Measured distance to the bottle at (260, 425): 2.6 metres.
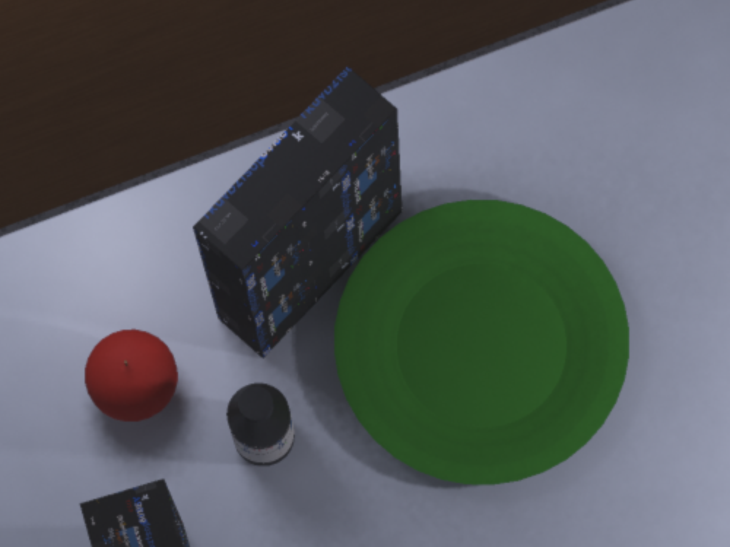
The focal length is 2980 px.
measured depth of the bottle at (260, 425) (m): 2.6
